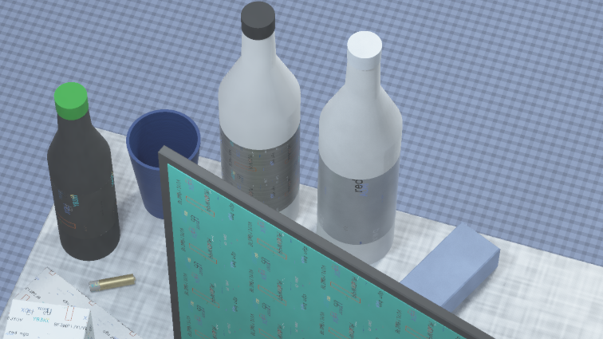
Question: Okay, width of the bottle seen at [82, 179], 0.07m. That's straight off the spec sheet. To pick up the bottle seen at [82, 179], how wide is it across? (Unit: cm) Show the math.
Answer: Physical span = 7.0 cm (from the question)
No estimate is needed, so the answer is 7.0 cm.
